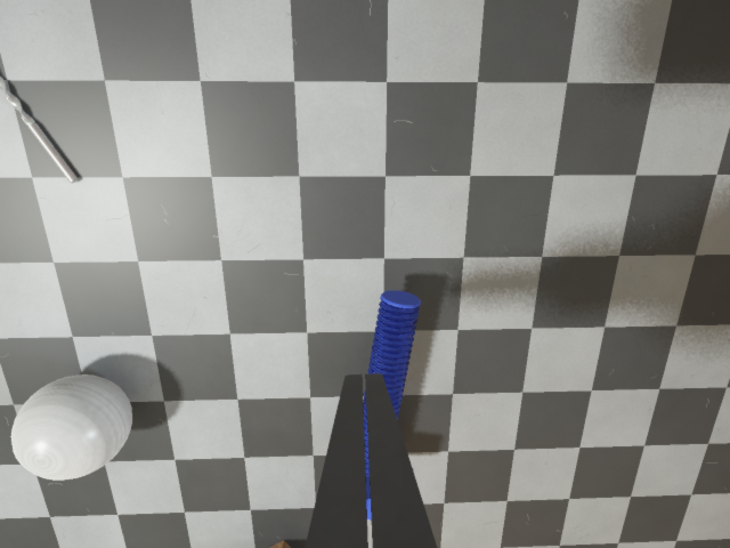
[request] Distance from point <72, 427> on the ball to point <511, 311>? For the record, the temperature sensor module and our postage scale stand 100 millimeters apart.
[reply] Roughly 180 millimeters.
